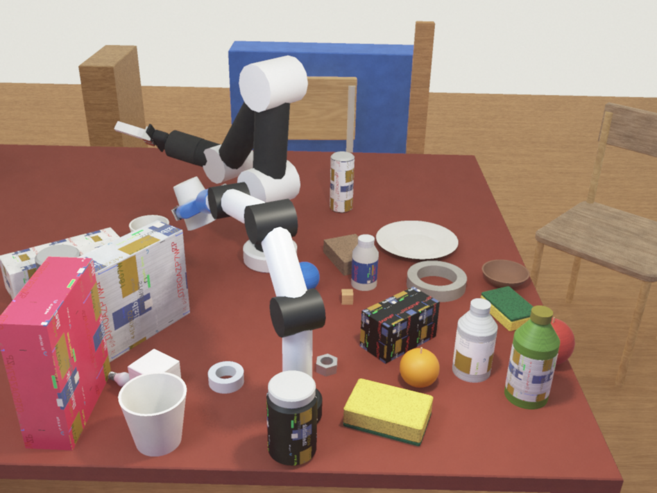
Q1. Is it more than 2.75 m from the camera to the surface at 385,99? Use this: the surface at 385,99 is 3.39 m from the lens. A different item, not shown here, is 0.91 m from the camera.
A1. Yes

